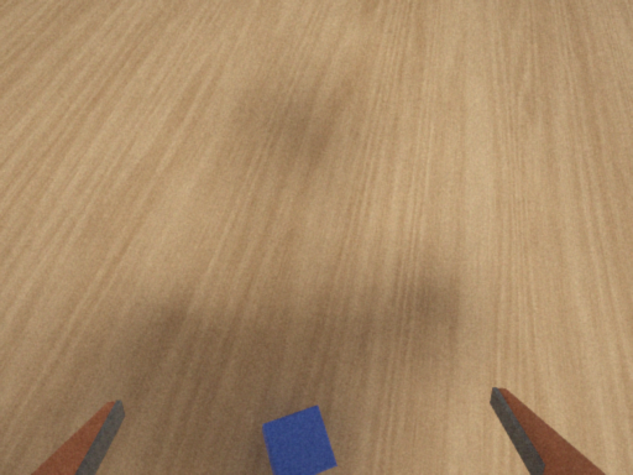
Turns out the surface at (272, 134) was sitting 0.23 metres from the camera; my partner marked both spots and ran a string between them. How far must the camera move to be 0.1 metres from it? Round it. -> It works out to 0.13 metres.
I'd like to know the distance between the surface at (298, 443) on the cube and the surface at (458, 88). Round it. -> I get 0.24 metres.
